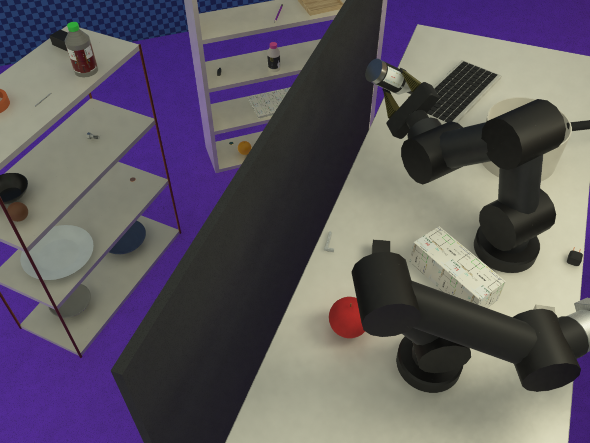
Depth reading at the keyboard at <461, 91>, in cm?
about 175.3 centimeters
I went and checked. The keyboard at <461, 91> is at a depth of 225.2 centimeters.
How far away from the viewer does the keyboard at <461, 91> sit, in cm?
225.2 centimeters
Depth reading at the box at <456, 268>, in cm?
about 162.7 centimeters
